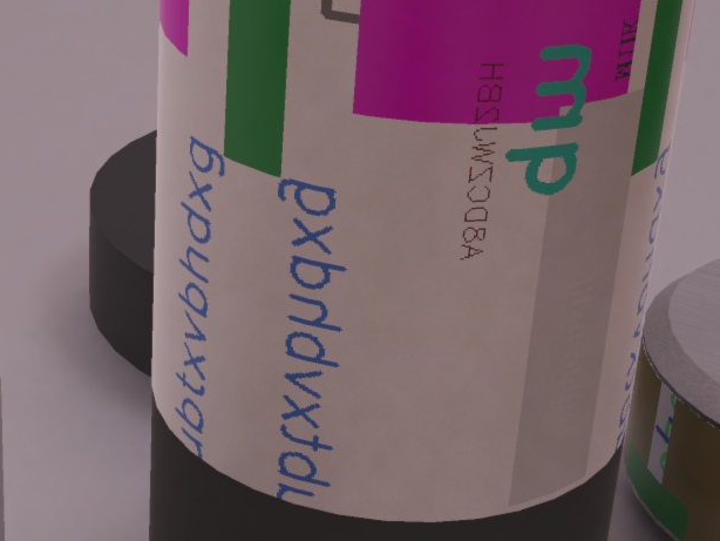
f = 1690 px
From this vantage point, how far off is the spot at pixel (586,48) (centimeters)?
21.3 centimetres
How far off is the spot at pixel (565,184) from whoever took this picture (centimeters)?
22.1 centimetres
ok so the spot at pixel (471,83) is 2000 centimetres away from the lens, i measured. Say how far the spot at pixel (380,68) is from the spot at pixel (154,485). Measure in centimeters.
9.2 centimetres
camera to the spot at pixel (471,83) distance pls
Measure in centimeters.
2000 centimetres can't be right. It looks like about 21 centimetres.
